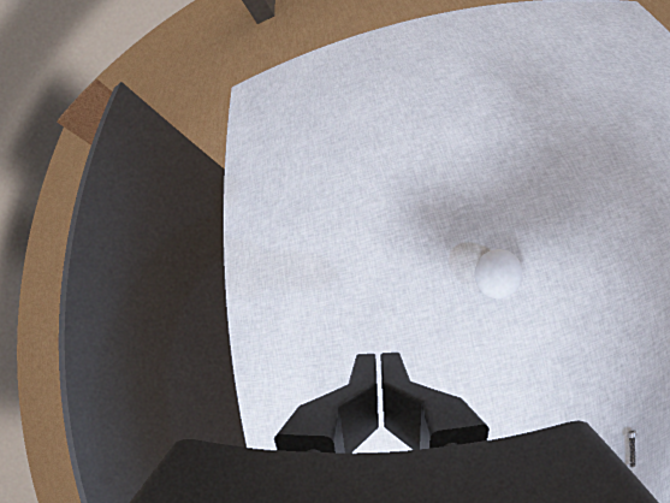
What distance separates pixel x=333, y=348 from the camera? Roughly 0.28 meters.
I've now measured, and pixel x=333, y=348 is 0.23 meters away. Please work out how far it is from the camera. That's 0.23 meters.
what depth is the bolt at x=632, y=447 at Depth: 0.123 meters.
